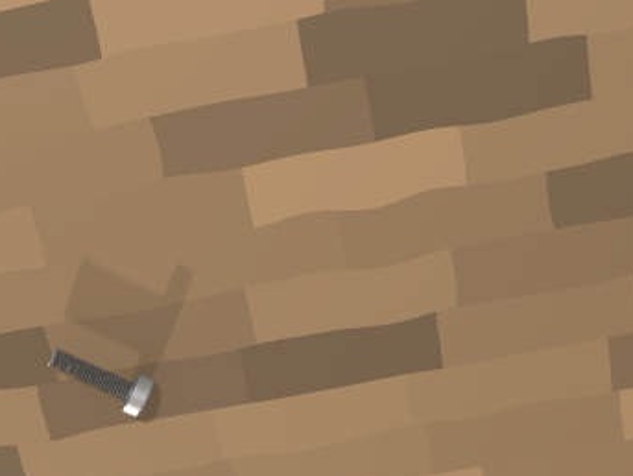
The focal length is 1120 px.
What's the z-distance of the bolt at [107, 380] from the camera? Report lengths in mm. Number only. 308
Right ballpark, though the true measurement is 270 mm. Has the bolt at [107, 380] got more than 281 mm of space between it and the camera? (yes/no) No.
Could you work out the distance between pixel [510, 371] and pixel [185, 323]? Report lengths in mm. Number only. 82
